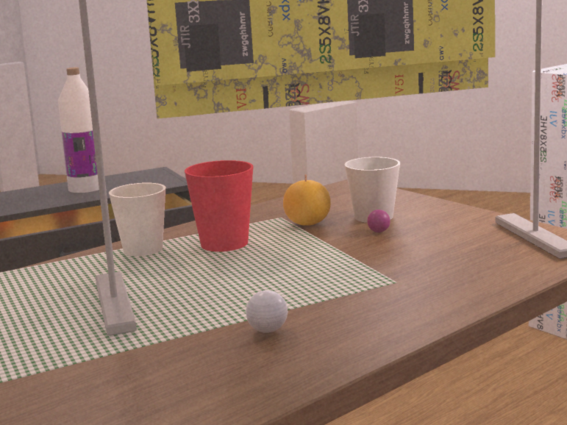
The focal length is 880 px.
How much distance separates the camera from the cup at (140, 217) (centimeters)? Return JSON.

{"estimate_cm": 112}

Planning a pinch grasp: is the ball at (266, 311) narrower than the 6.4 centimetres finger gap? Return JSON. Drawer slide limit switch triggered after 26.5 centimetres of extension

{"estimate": true}

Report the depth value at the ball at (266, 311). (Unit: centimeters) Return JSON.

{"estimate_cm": 87.4}

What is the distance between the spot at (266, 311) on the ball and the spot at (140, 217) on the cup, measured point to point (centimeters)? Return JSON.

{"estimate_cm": 31.7}

